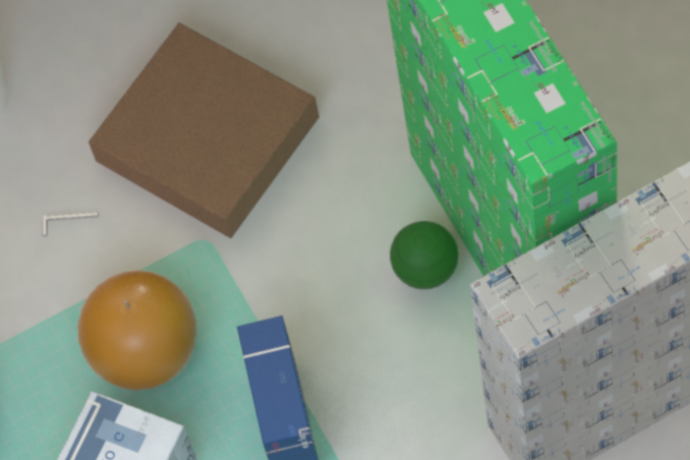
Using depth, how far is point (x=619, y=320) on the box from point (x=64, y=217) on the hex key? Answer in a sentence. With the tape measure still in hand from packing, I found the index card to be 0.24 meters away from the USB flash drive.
As the crow flies, point (x=619, y=320) on the box to point (x=64, y=217) on the hex key is 0.46 meters.

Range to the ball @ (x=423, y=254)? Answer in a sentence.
Measured from the camera, the ball @ (x=423, y=254) is 1.82 meters away.

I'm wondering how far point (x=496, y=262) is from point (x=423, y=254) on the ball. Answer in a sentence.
As the crow flies, point (x=423, y=254) on the ball to point (x=496, y=262) is 0.06 meters.

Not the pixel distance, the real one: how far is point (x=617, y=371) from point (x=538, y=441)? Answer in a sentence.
A string stretched from point (x=617, y=371) to point (x=538, y=441) would measure 0.07 meters.

